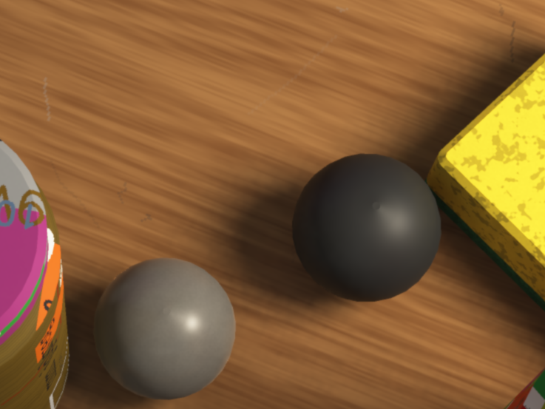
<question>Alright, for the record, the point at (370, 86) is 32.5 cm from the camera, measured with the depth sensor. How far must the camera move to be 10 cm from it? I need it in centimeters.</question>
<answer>22.5 cm</answer>
